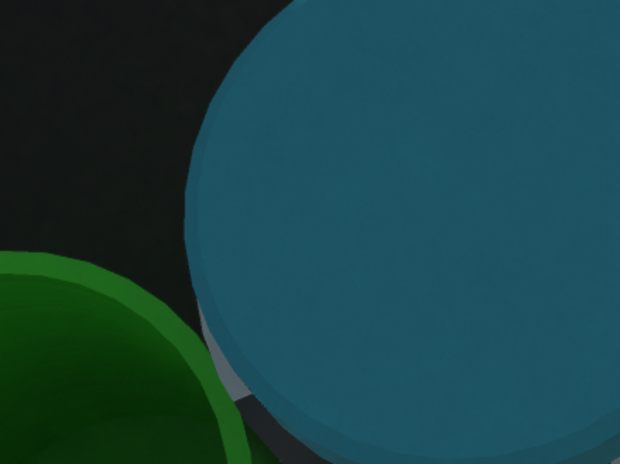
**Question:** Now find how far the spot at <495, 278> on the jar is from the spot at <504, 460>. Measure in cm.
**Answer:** 2.1 cm

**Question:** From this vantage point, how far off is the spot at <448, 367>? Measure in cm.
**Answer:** 26.9 cm

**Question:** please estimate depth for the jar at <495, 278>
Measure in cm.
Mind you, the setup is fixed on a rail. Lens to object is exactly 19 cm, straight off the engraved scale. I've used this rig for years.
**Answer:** 19 cm

